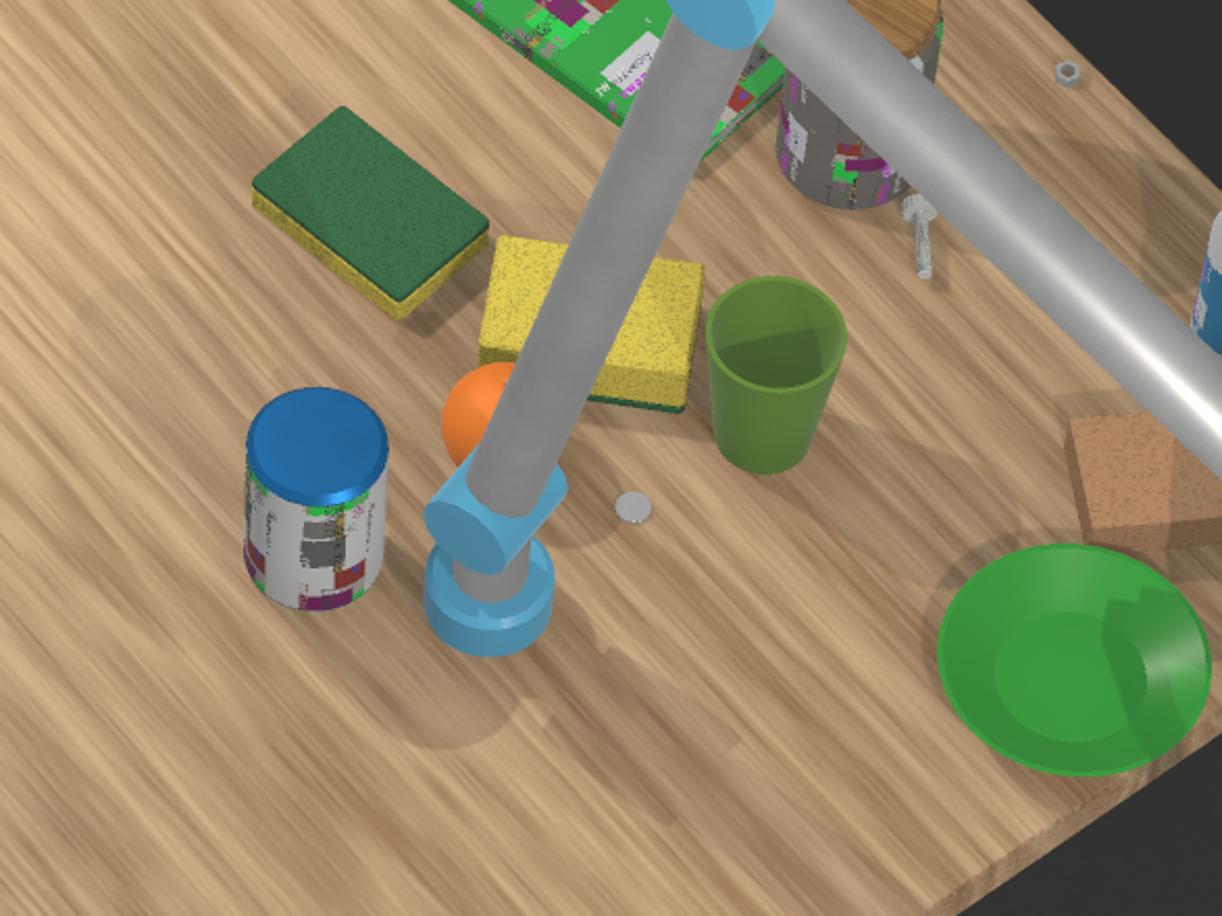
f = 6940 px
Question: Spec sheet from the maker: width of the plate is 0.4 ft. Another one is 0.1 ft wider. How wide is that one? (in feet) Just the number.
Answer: 0.5

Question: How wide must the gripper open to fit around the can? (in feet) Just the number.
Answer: 0.2

